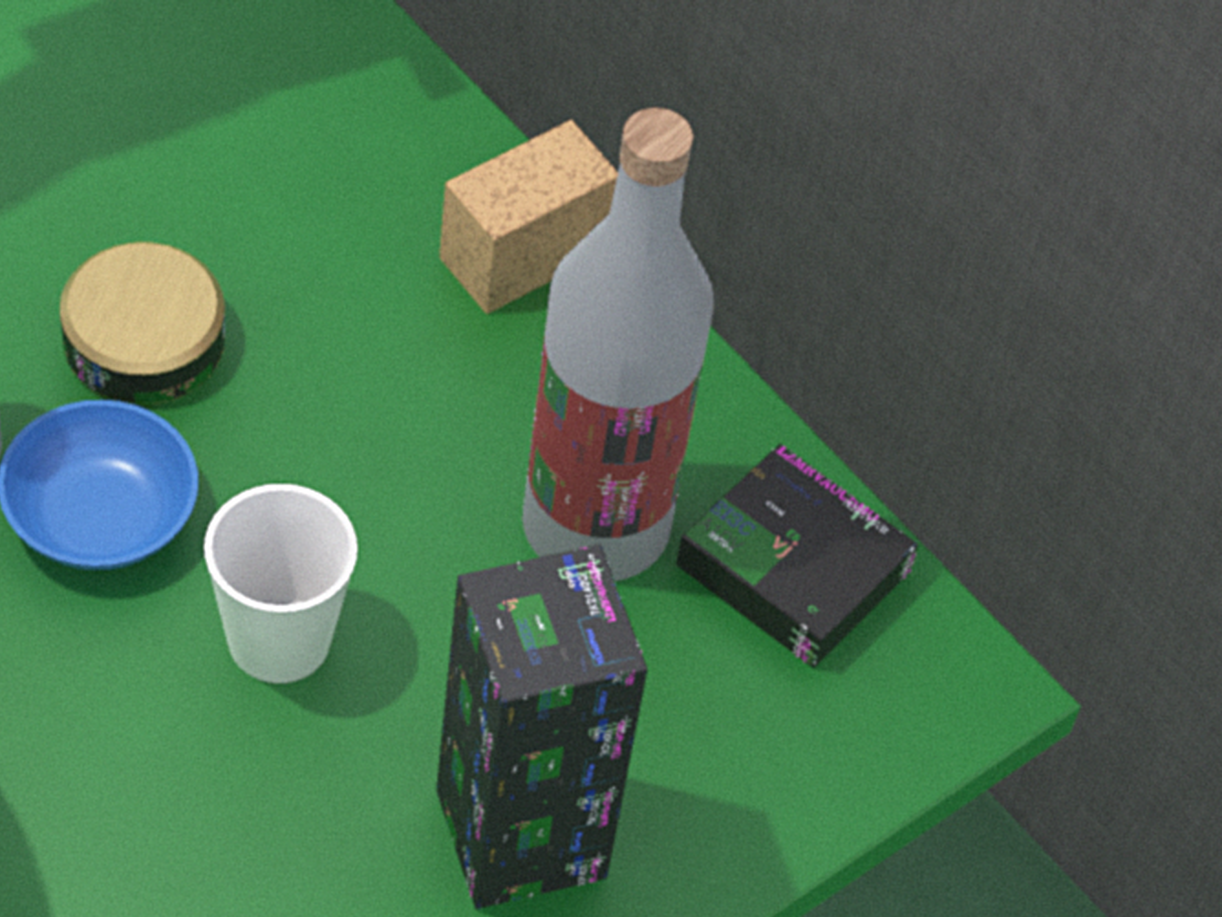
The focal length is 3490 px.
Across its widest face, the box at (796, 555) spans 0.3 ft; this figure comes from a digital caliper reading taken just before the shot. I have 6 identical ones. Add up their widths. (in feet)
1.8 ft
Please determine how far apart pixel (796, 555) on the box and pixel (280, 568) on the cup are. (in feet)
0.8 ft
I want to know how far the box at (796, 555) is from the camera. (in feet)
5.5 ft
